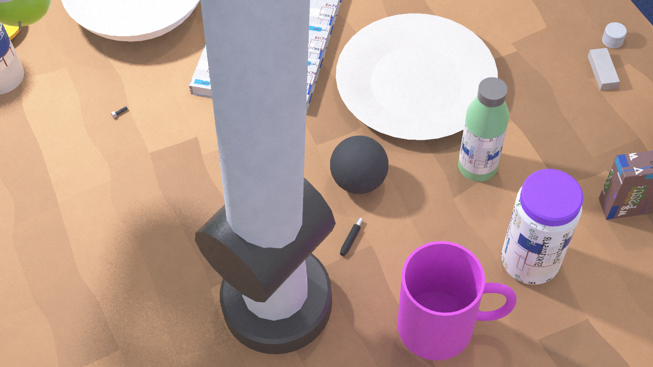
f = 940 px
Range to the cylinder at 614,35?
117.8cm.
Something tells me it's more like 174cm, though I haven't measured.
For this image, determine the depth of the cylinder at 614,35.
117.8cm.
